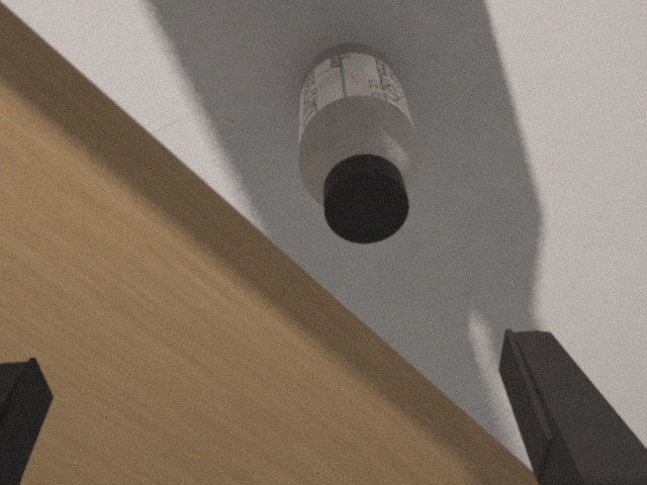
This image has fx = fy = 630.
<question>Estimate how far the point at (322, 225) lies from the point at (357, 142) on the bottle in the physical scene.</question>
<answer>13.1 cm</answer>
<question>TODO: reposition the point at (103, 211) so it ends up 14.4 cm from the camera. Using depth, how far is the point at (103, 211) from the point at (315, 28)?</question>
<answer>102.1 cm</answer>
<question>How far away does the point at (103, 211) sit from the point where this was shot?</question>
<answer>121.7 cm</answer>
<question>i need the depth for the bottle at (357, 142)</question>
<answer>22.5 cm</answer>
